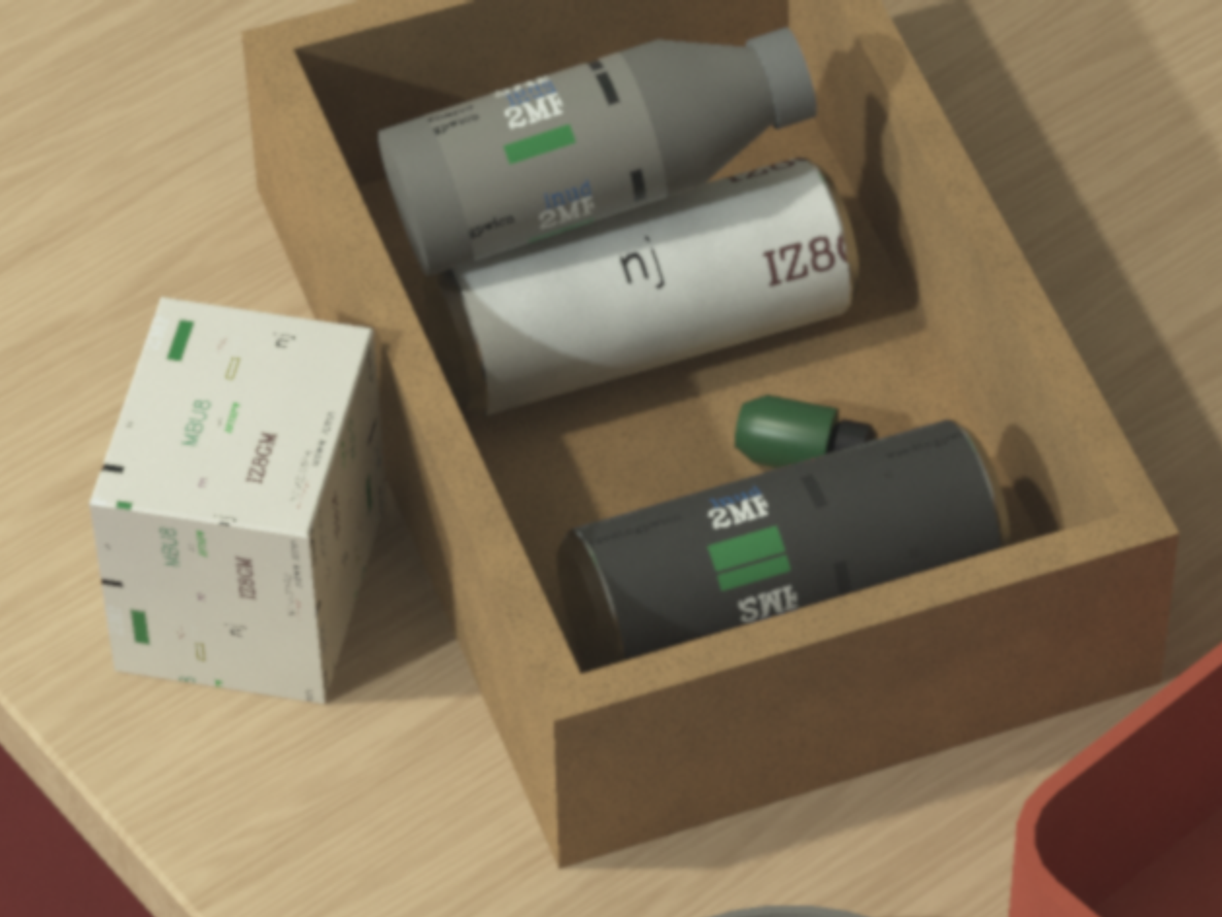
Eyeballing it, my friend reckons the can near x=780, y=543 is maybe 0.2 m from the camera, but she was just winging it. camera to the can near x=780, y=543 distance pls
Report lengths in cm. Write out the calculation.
Real span ≈ 13.9 cm
Opposite edges: (563, 605), (996, 478)
Span in the image = √((996 - 563)² + (605 - 478)²) = 451 px
Focal length ≈ 5070 px
Depth = focal length · real span / span in the image = 5070 · 13.9 / 451 = 156.3 cm
